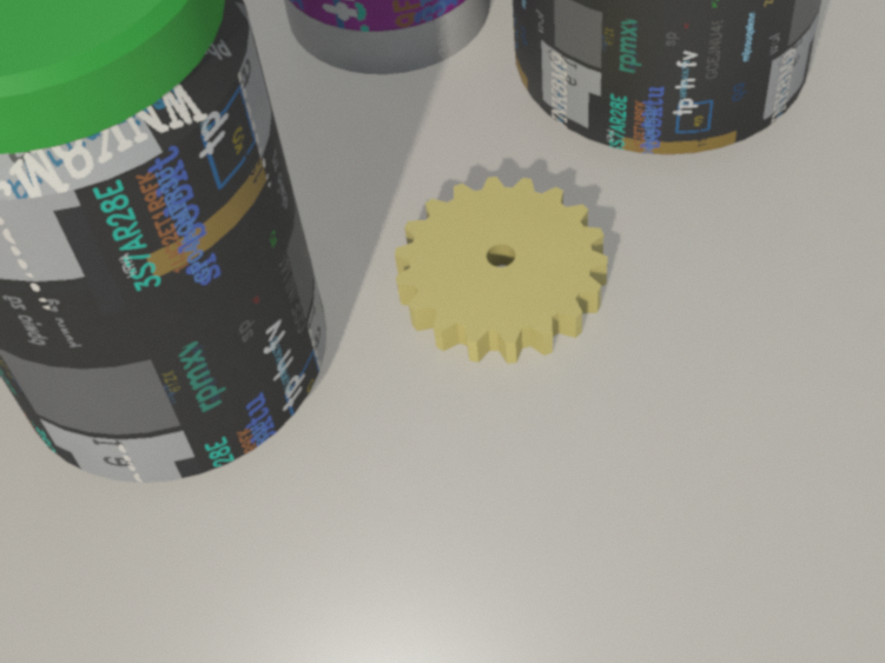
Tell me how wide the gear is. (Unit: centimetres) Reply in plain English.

The gear has a width of 4.8 centimetres.

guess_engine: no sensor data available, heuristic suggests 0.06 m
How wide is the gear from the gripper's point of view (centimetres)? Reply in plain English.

Edge to edge, the gear spans 4.8 centimetres.

